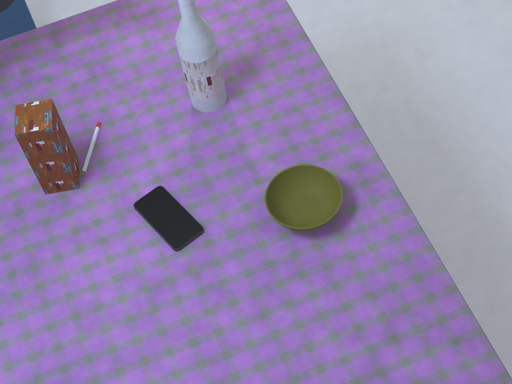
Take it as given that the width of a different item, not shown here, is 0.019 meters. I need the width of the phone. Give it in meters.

0.07

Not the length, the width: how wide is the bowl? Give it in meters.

0.14

